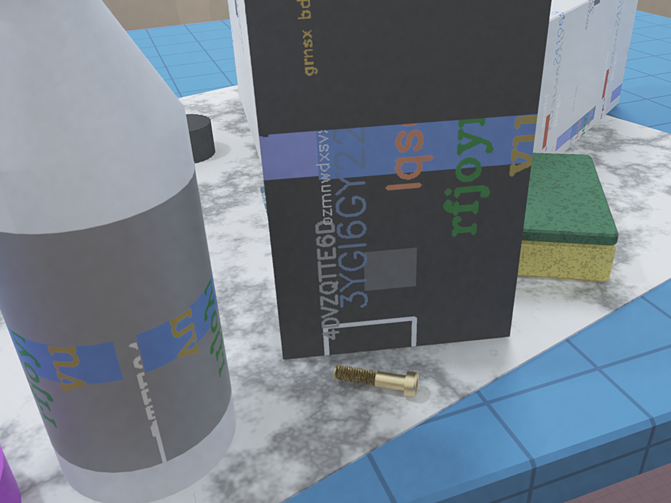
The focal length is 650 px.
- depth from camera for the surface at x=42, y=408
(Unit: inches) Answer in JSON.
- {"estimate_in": 7.5}
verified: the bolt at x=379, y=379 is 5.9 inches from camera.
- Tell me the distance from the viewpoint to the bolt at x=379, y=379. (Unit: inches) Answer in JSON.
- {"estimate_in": 5.9}
